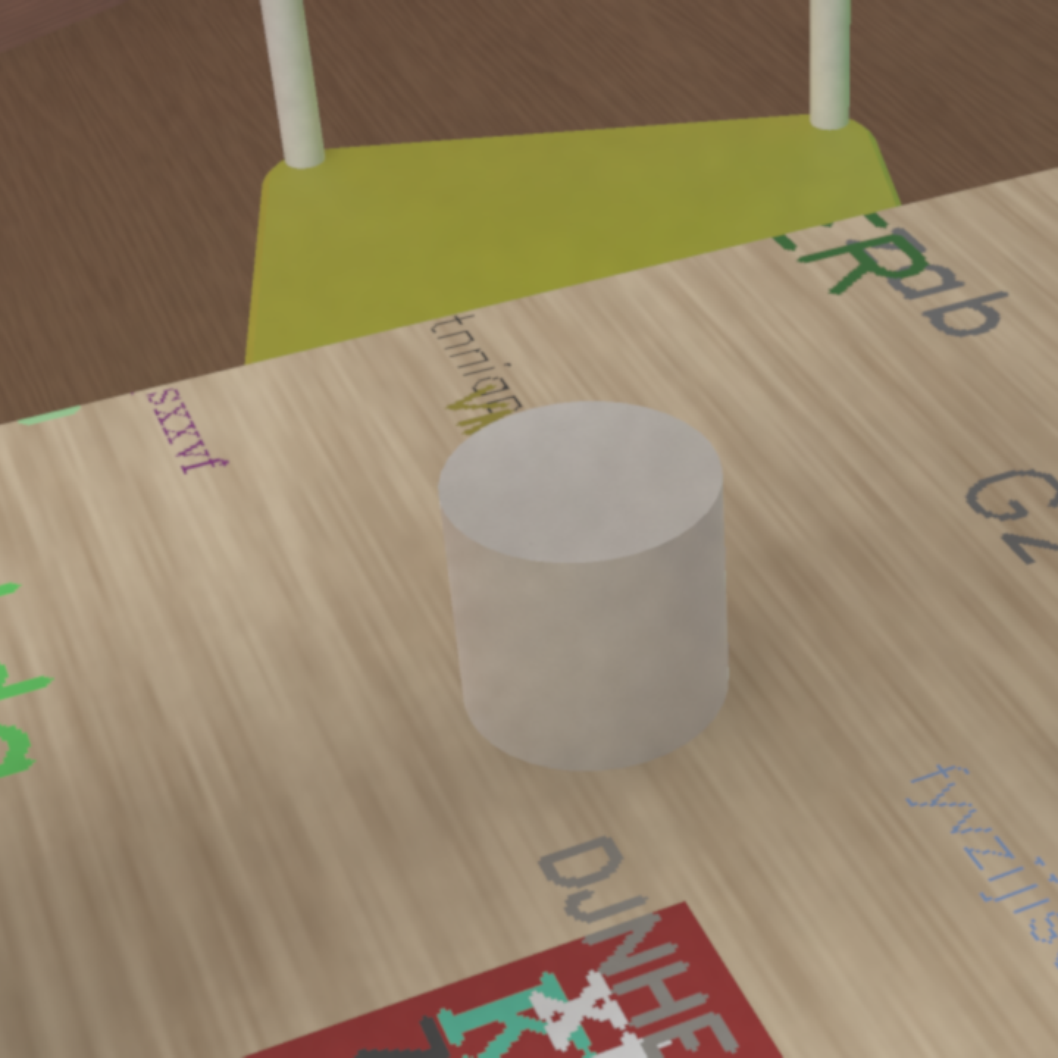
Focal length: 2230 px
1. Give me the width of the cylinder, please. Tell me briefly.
4.3 centimetres
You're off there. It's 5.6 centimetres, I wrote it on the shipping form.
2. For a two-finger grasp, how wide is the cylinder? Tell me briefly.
5.6 centimetres wide.
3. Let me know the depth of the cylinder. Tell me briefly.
It's 43.9 centimetres away.
